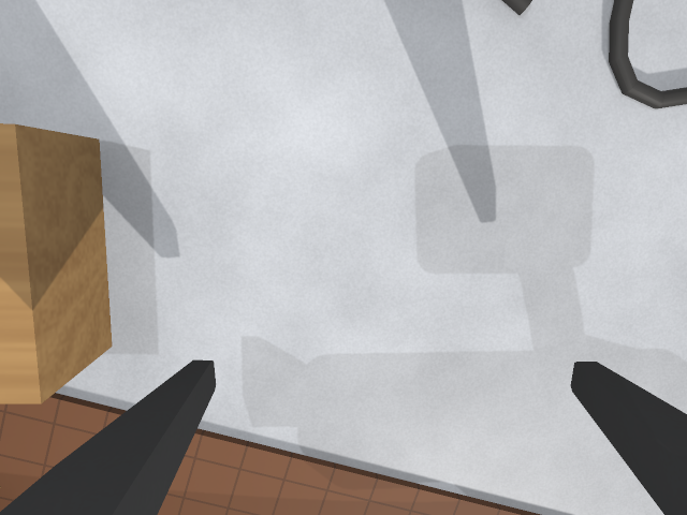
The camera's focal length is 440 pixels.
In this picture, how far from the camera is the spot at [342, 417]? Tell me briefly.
Roughly 135 mm from the viewpoint.

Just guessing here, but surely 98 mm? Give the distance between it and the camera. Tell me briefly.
Looks like 135 mm.

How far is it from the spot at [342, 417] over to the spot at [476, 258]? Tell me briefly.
Approximately 62 mm.

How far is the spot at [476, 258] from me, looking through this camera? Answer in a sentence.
I'd say 128 mm.

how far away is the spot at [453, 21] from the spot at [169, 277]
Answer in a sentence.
The distance is about 103 mm.

